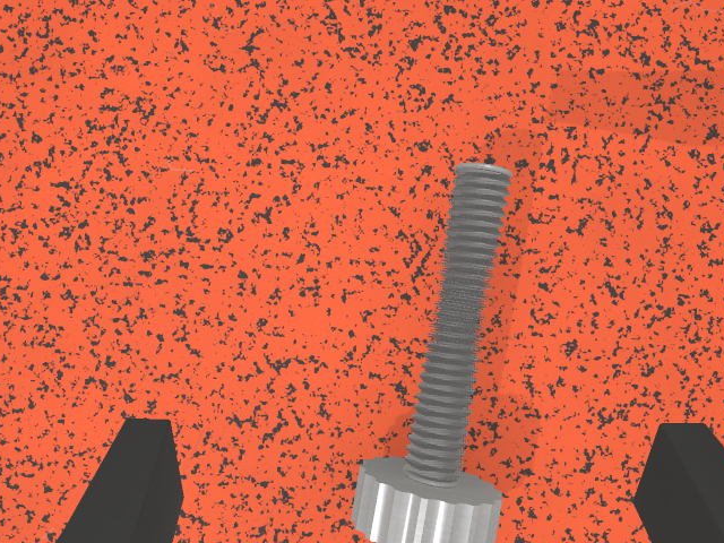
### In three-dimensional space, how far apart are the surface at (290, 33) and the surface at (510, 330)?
5.5 inches

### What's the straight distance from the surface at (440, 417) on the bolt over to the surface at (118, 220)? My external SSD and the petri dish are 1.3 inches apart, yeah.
5.4 inches

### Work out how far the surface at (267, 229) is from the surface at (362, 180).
1.6 inches

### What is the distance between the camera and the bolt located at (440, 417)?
8.6 inches

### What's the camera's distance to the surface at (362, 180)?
9.8 inches

